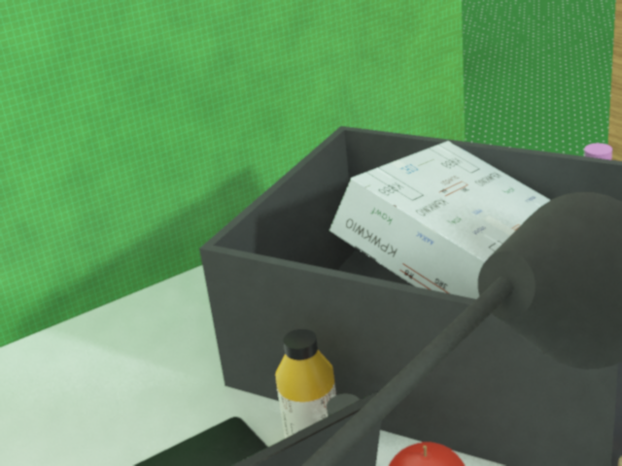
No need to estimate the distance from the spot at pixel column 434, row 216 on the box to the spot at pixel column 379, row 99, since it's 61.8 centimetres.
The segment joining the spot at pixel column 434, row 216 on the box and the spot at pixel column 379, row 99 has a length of 61.8 centimetres.
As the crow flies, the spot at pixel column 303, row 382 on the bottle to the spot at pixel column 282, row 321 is 10.4 centimetres.
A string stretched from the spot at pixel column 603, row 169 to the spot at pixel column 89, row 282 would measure 77.4 centimetres.
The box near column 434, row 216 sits 109.2 centimetres from the camera.
